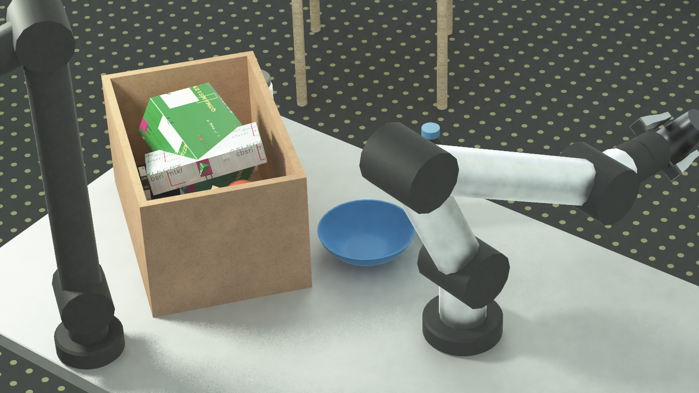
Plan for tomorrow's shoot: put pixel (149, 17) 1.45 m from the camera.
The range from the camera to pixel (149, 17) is 5.32 m.
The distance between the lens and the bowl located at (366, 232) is 3.03 m.
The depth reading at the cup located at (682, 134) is 2.98 m.
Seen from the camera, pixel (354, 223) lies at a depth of 3.03 m.
